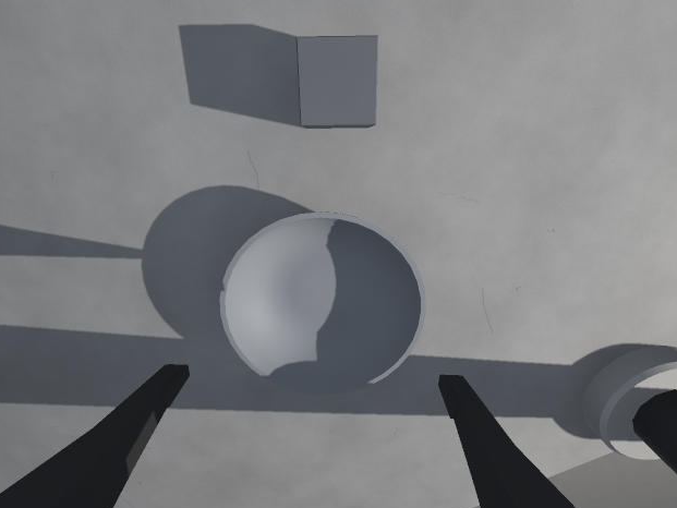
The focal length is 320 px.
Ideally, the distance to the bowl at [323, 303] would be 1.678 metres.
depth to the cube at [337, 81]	0.139 metres.
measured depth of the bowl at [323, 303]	0.211 metres.
